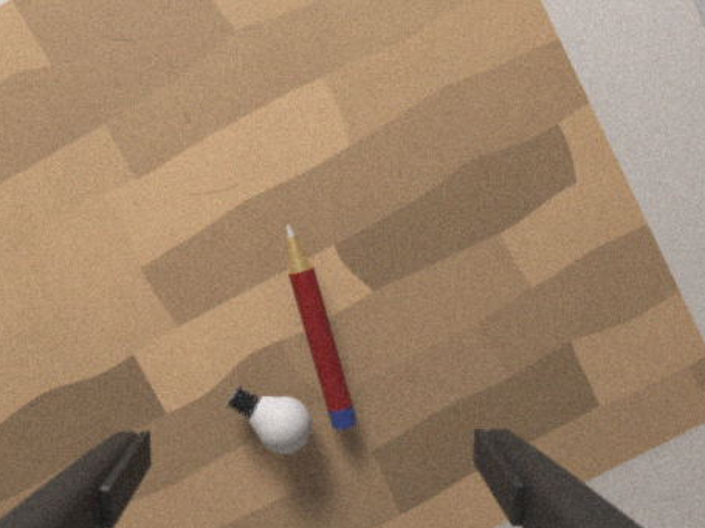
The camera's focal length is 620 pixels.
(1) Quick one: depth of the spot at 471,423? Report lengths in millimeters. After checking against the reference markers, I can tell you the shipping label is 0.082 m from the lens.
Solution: ~287 mm
